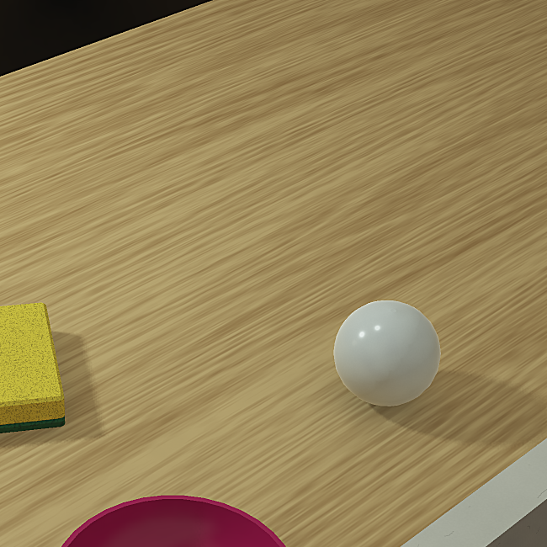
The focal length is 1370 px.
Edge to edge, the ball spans 65 mm.
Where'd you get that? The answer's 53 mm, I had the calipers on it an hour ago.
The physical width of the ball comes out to 53 mm.
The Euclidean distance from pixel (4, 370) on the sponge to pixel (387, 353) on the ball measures 194 mm.
